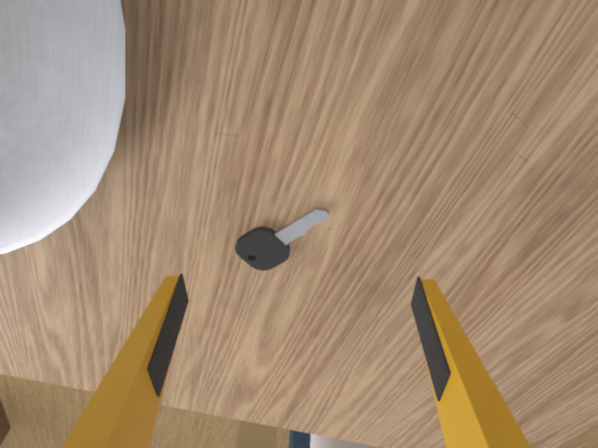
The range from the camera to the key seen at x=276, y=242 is 19cm.
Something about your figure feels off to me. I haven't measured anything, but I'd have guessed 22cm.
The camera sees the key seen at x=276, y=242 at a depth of 19cm.
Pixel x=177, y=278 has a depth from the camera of 13cm.
